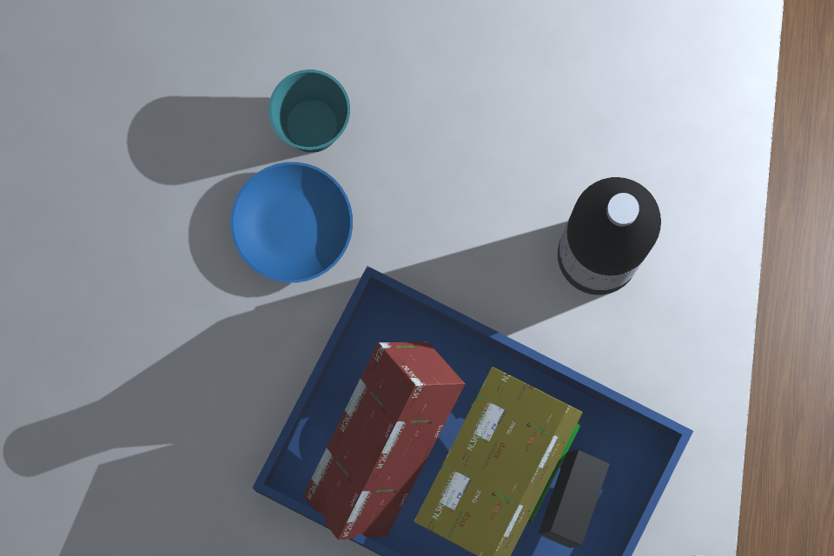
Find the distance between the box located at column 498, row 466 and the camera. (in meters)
2.65 metres

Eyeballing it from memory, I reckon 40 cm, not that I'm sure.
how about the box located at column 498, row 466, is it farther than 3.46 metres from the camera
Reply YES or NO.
NO

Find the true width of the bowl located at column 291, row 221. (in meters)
0.13 metres

